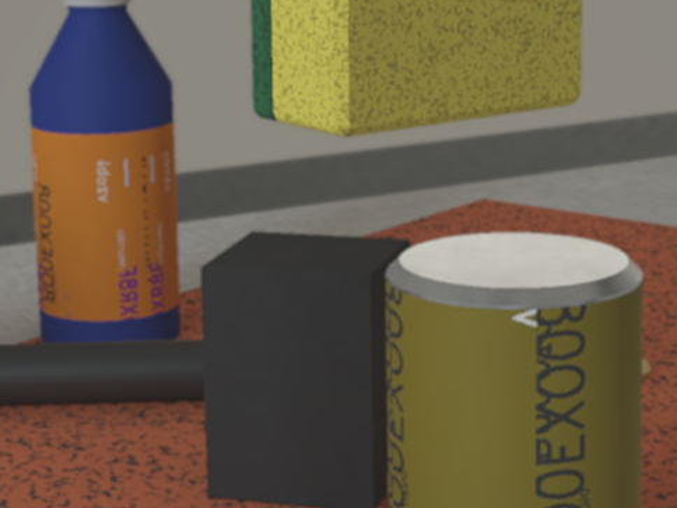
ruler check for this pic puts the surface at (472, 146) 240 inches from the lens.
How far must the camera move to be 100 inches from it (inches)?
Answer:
140 inches
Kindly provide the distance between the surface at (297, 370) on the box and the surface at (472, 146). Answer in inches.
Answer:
213 inches
